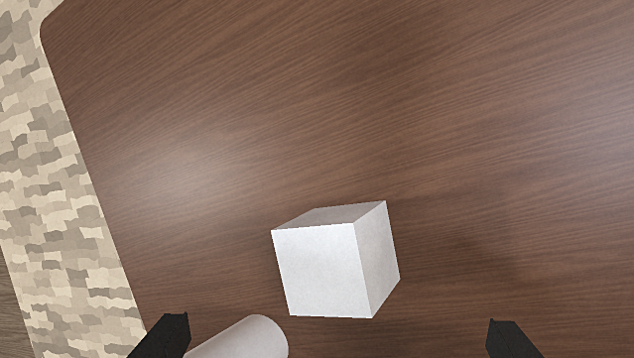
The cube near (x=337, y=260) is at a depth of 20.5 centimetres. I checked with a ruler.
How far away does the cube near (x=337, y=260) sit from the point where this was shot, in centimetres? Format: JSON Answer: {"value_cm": 20.5}
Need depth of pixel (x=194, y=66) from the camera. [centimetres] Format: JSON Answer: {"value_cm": 29.4}
